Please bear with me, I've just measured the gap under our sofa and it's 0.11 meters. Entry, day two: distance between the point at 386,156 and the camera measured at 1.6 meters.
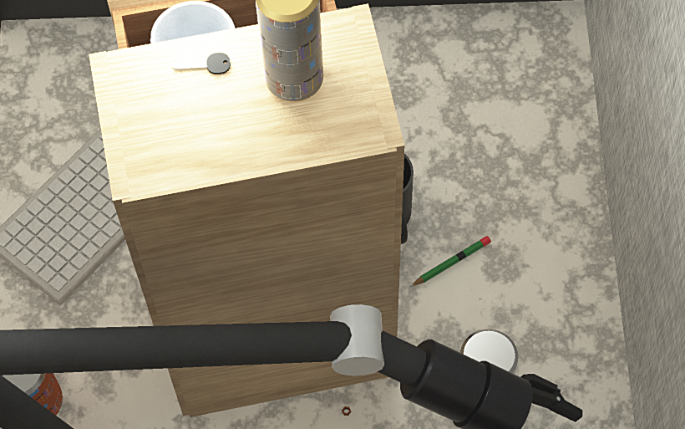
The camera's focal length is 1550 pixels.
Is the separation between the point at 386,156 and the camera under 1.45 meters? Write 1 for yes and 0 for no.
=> 0
